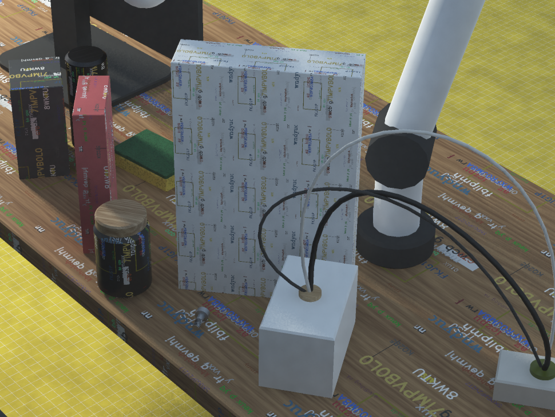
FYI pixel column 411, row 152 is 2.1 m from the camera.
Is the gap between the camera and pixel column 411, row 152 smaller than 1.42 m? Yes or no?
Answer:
No
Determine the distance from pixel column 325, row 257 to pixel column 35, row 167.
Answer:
0.58 m
